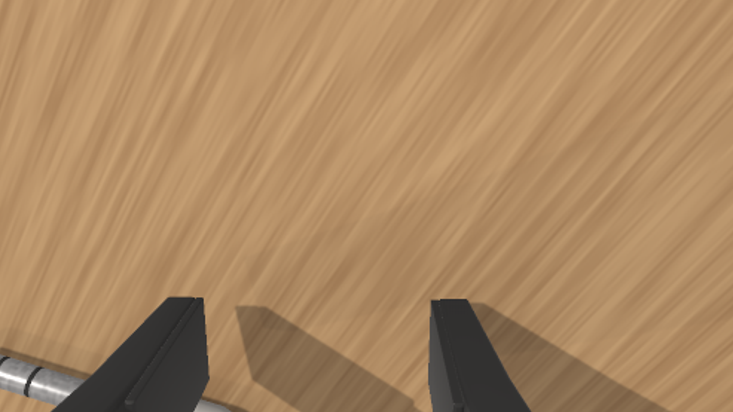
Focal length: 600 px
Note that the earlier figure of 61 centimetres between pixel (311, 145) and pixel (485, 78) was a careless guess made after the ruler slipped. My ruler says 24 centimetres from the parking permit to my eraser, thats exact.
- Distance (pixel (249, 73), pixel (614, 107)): 6 centimetres.
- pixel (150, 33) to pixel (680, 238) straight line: 10 centimetres.
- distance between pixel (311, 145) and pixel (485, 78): 3 centimetres.
